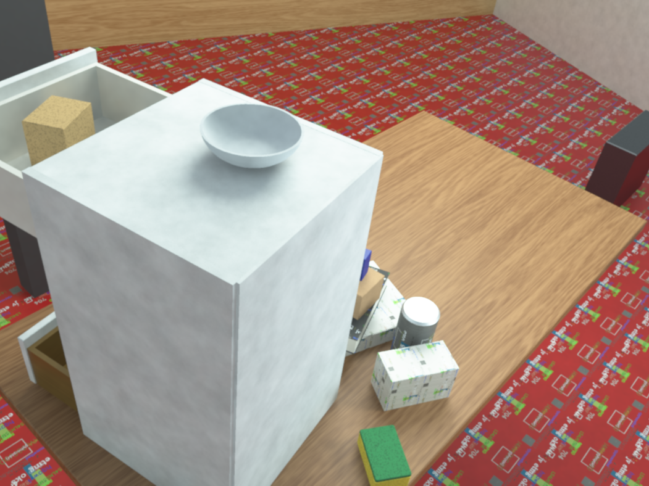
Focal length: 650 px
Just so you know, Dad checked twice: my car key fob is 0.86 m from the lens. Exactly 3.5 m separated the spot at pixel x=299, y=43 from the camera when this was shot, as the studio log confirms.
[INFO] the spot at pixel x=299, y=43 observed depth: 3.5 m
